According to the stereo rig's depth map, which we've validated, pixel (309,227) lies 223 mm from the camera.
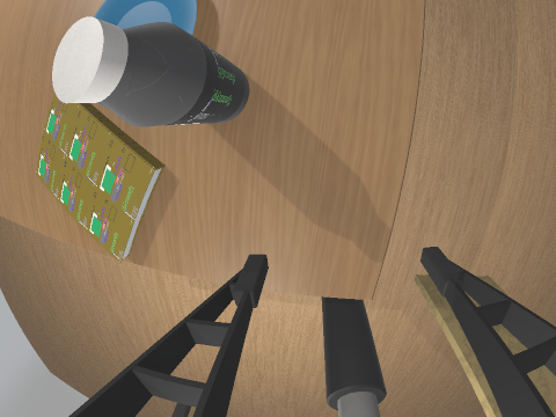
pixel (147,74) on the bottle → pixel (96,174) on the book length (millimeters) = 195
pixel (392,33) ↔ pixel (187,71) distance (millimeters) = 170
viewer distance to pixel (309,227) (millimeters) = 223
